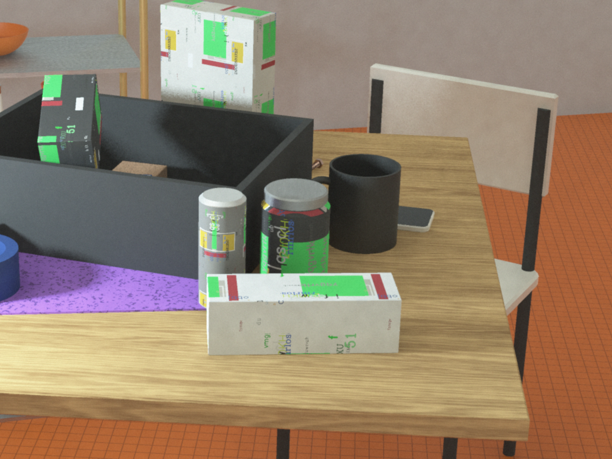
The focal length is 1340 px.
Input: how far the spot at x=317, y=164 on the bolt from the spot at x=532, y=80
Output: 3.6 m.
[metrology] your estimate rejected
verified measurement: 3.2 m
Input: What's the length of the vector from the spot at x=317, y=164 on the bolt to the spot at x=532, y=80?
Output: 3.2 m.
